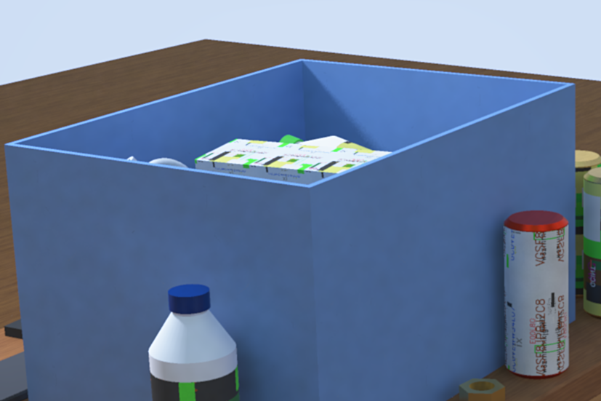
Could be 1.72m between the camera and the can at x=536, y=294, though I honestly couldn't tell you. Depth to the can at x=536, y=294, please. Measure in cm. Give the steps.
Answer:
Real size: about 14.0 cm
Edges: (535, 210), (535, 378)
Size in the image = 378 - 210 = 168 px
Focal length: about 1700 px
Depth = focal length * real size / size in the image = 1700 * 14.0 / 168 = 141.7 cm
